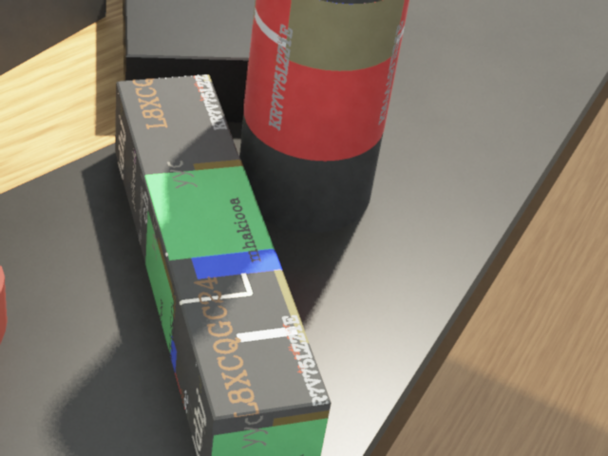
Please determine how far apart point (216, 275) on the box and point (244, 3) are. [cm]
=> 18.7 cm
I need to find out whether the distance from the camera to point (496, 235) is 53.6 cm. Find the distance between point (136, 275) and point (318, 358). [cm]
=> 8.3 cm
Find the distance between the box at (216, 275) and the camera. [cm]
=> 47.2 cm
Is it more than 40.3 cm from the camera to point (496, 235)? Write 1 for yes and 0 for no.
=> 1
